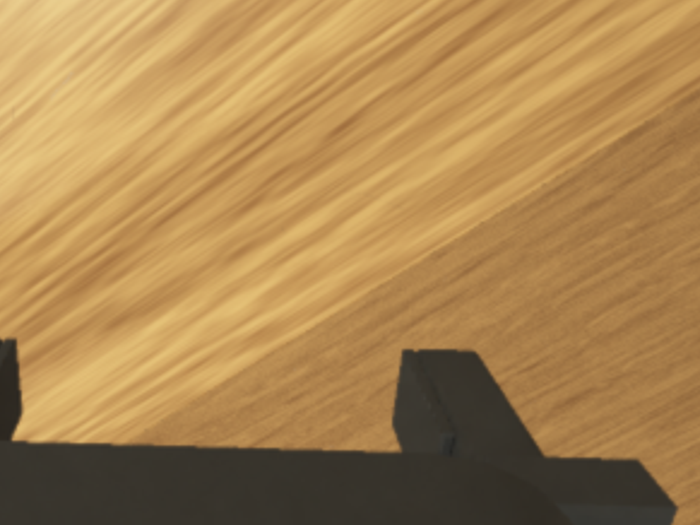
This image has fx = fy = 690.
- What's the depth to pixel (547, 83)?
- 40 centimetres.
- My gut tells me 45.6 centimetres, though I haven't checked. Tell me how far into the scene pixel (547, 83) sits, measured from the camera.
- 40 centimetres.
